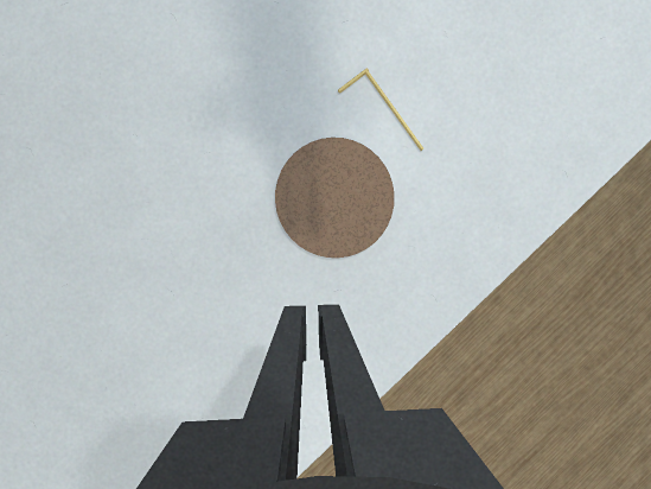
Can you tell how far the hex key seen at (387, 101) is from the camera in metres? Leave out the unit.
0.25
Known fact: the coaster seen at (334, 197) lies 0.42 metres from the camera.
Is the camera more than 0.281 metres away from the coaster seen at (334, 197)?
Yes
